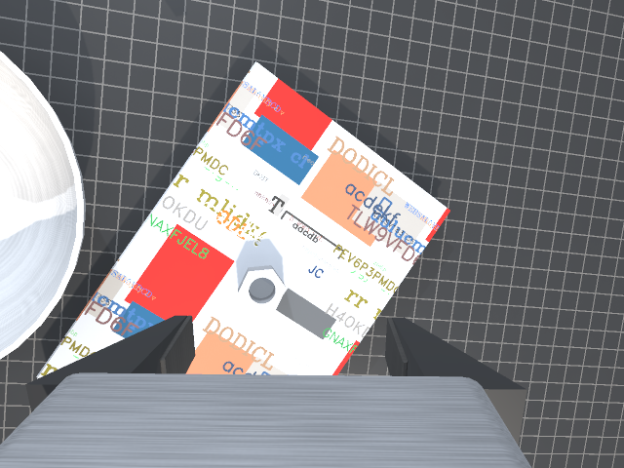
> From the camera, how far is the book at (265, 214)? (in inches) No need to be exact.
10
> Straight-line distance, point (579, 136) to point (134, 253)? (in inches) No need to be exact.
13
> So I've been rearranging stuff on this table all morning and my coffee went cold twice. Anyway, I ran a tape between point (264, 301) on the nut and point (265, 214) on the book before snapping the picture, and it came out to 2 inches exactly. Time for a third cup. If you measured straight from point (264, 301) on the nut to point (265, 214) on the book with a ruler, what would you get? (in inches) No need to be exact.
2
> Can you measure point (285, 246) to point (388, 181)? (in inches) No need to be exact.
3
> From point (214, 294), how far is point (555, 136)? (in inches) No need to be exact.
10
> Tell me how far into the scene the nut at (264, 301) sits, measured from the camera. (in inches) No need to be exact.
10
